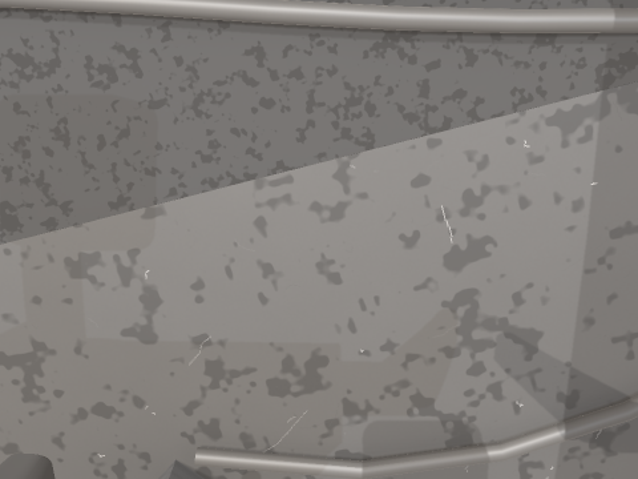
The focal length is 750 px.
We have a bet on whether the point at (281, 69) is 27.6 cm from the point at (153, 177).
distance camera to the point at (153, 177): 19.9 cm
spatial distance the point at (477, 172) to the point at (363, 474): 9.7 cm
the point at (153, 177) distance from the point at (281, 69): 4.4 cm
